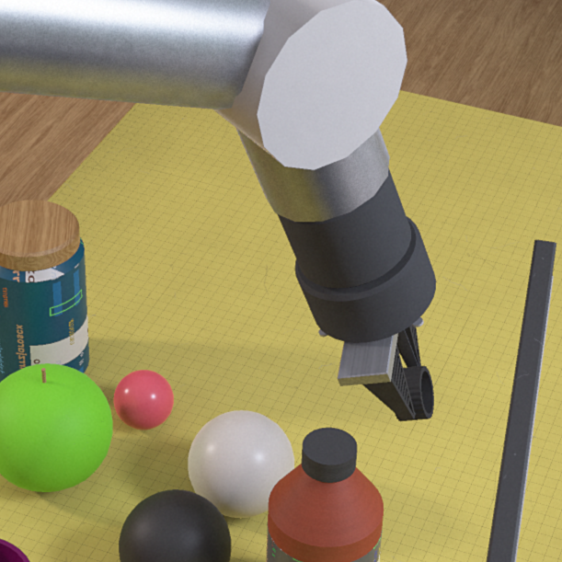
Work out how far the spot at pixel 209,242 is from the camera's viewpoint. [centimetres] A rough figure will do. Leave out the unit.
133
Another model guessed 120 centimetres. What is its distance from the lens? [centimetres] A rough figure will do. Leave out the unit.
133
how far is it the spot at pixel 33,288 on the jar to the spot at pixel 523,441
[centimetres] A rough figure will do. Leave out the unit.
64
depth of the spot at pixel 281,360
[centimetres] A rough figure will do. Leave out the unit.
122
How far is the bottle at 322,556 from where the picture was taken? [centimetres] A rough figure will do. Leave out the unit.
94
